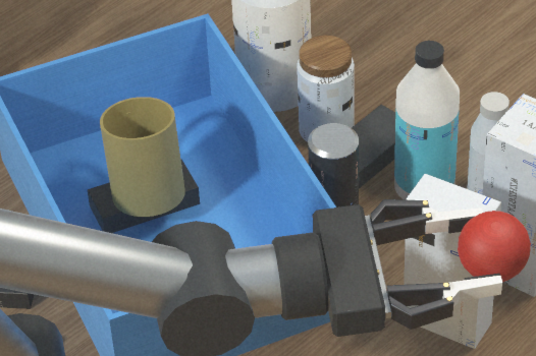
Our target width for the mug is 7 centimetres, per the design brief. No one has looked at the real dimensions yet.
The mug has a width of 8 centimetres.
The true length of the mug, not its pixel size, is 13 centimetres.
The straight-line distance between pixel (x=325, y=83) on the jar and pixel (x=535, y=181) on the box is 31 centimetres.
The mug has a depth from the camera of 192 centimetres.
